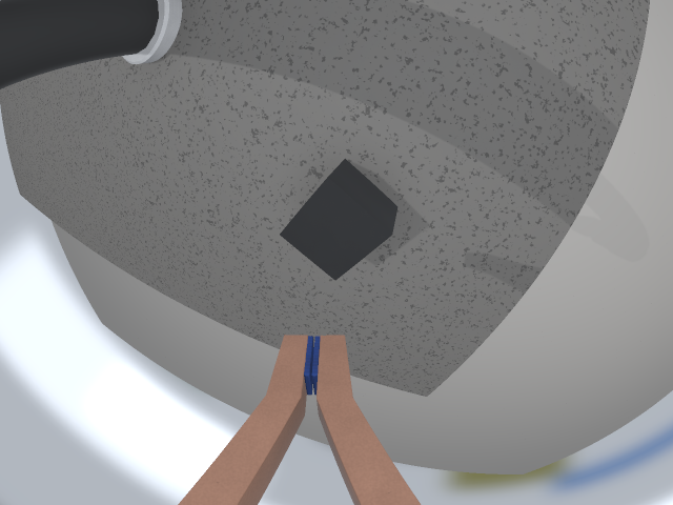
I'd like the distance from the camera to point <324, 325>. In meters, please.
0.336
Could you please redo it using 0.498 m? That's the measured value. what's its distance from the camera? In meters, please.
0.498
